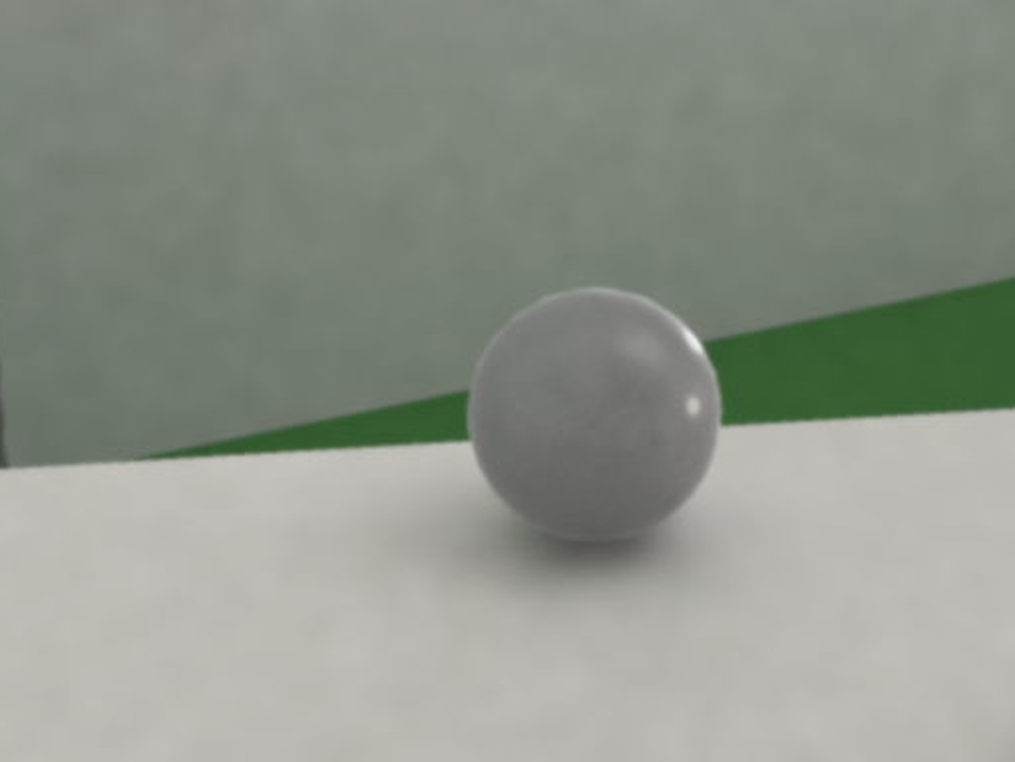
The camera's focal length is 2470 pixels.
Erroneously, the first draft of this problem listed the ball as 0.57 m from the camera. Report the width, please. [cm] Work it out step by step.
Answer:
Distance from the camera ~ 40.8 cm
Edge pixels: (468, 414), (719, 414)
Apparent size = 719 - 468 = 251 px
True size = distance from the camera * apparent size / focal length = 40.8 * 251 / 2470 = 4.1 cm
